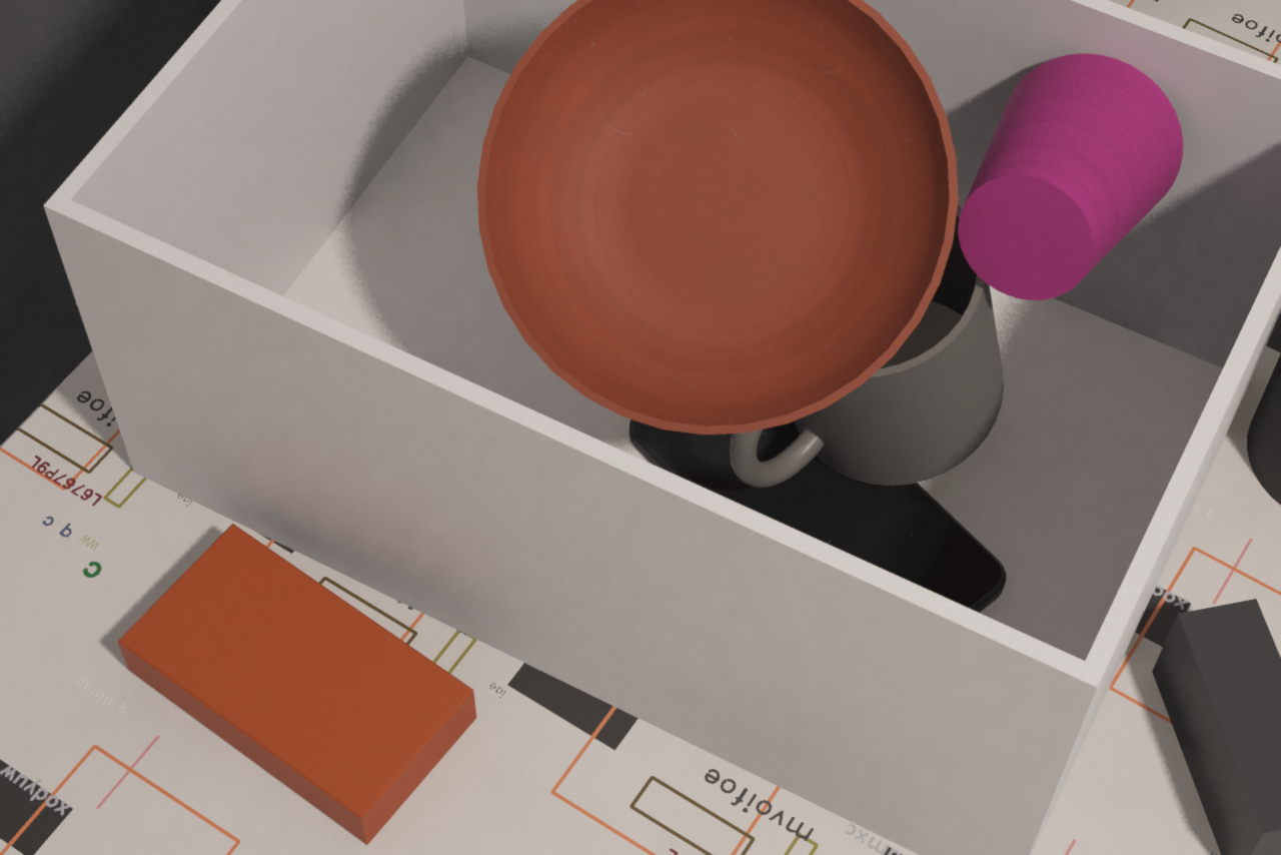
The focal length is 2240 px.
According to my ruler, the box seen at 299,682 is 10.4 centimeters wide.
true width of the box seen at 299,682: 10.4 centimeters
